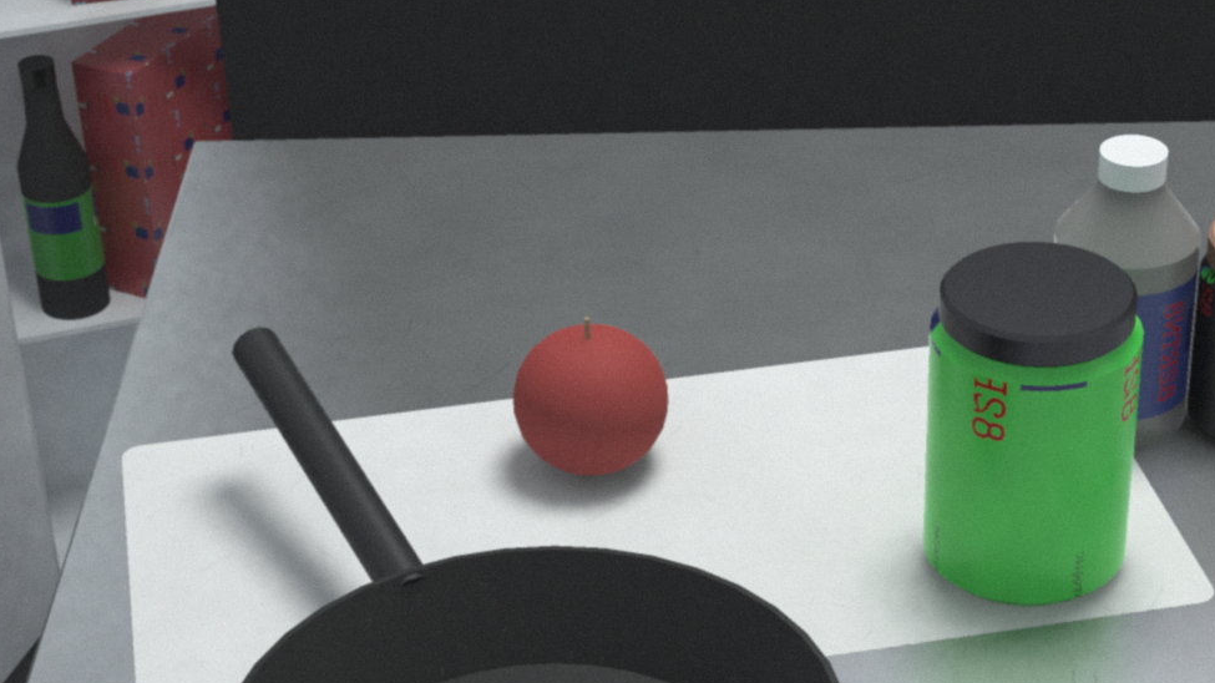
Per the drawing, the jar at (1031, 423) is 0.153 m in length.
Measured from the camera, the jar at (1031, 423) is 1.127 m away.
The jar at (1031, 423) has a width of 0.085 m.
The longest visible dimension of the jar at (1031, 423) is 0.153 m.
